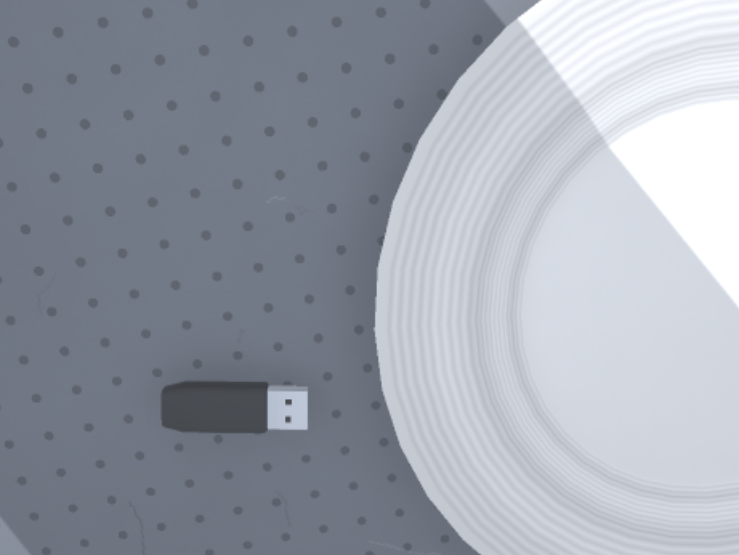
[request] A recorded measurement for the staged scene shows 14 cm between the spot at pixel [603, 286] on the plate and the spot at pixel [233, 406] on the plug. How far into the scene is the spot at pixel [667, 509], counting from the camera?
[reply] The depth is 26.3 cm.
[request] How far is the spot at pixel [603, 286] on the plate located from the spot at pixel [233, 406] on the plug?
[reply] That's given as 14 cm.
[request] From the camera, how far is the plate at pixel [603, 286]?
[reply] The depth is 24.8 cm.
